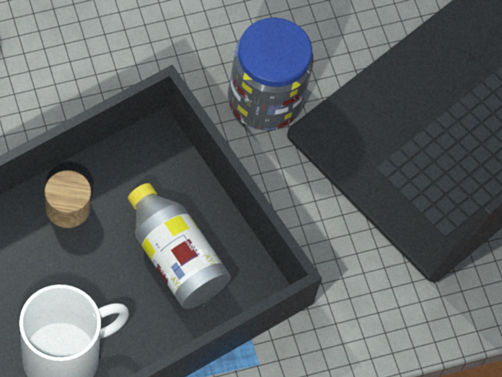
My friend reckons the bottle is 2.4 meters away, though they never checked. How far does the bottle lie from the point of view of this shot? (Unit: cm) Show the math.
Actual size ≈ 6.2 cm
Edges: (150, 258), (197, 227)
Size in pixels = √((197 - 150)² + (258 - 227)²) = 56 px
Focal length ≈ 1830 px
Distance = focal length · actual size / size in pixels = 1830 · 6.2 / 56 = 202.6 cm
